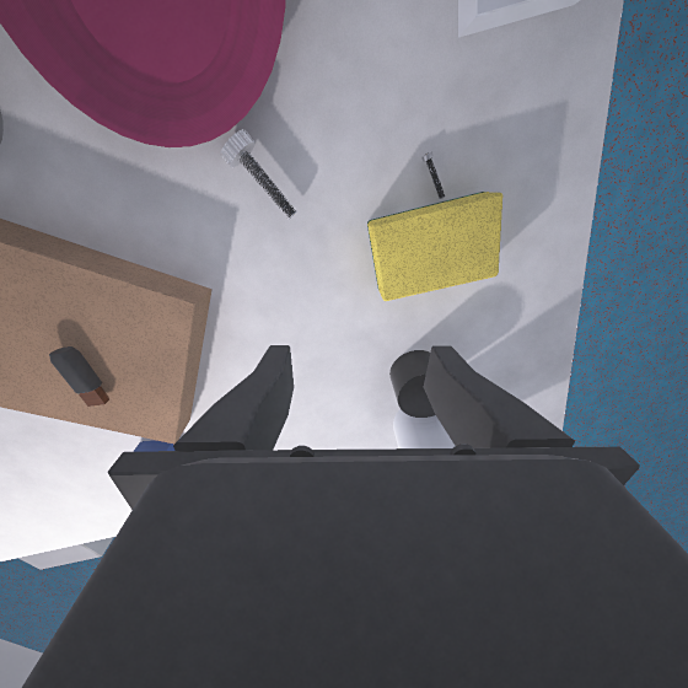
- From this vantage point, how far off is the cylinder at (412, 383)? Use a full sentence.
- In camera coordinates, the cylinder at (412, 383) has a depth of 26cm.
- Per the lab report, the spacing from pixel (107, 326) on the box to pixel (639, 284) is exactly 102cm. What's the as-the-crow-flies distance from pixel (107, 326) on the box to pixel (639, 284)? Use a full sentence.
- The distance from pixel (107, 326) on the box to pixel (639, 284) is 102cm.
